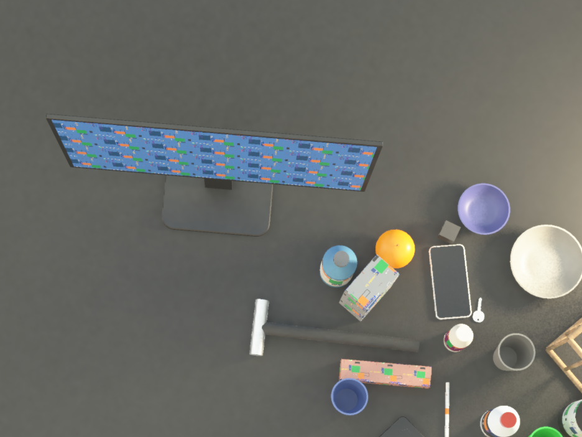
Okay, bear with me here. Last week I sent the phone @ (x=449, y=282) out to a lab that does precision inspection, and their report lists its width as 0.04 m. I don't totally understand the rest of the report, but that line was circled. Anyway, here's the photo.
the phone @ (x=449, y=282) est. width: 0.04 m.
